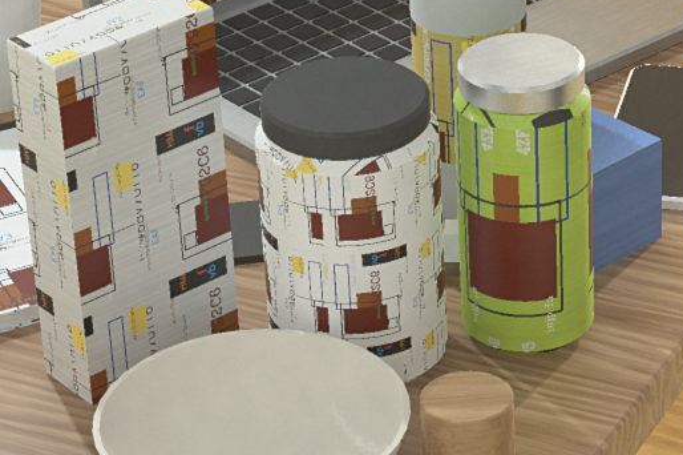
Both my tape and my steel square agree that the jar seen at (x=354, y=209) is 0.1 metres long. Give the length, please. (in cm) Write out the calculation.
Real span ≈ 10.0 cm (your figure)
There's nothing to calculate: the length is 10.0 cm.
